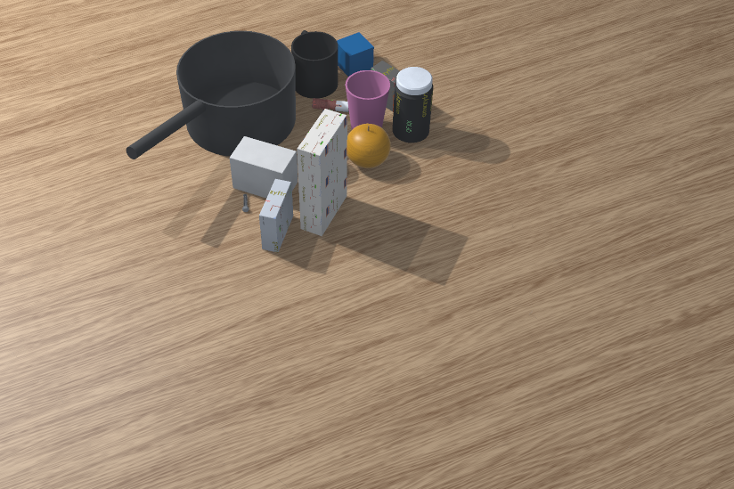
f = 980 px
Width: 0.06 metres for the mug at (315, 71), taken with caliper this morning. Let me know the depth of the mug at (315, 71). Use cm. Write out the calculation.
Physical size ≈ 6.0 cm (given)
Edges: (295, 64), (338, 64)
Size in pixels = 338 - 295 = 43 px
Depth = focal length × physical size / size in pixels = 980 × 6.0 / 43 = 136.7 cm
